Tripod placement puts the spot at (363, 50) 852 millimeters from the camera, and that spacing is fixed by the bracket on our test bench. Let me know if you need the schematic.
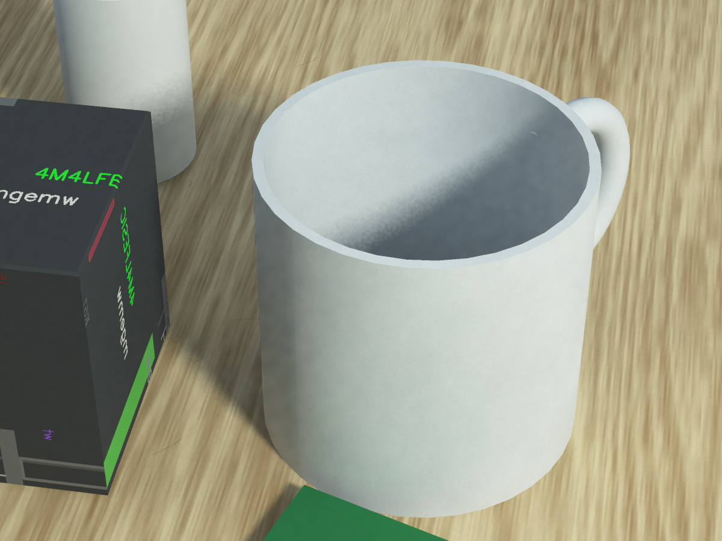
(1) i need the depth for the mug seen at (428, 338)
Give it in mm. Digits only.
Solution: 571
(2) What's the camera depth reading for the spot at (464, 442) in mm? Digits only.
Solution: 603
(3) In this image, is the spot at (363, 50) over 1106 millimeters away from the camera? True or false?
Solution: false
